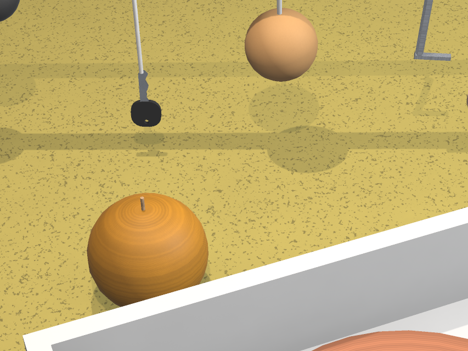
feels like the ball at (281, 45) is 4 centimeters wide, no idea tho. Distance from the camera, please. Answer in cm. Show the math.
True size ≈ 5.5 cm
Edge pixels: (255, 19), (306, 70)
Apparent size = √((306 − 255)² + (70 − 19)²) = 72 px
Focal length ≈ 1030 px
Depth = focal length × true size ÷ apparent size = 1030 × 5.5 ÷ 72 = 78.7 cm
